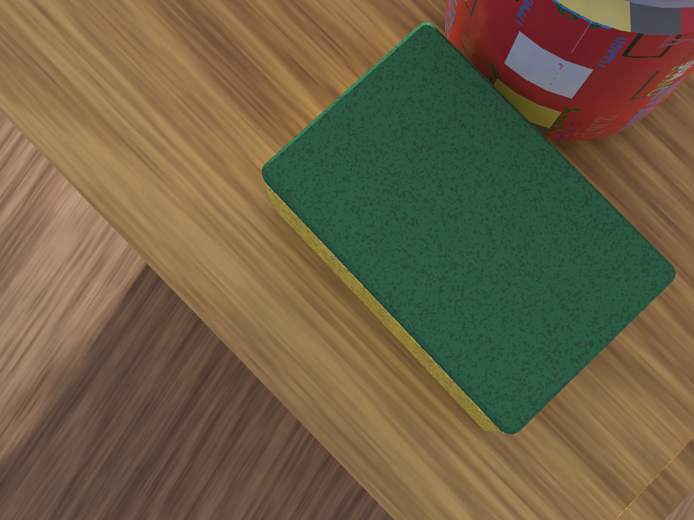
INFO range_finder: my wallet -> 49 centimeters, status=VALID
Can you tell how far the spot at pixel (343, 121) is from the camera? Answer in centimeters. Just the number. 24
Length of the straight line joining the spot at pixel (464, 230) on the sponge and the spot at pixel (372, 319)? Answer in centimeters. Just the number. 5
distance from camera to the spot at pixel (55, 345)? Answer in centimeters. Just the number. 83
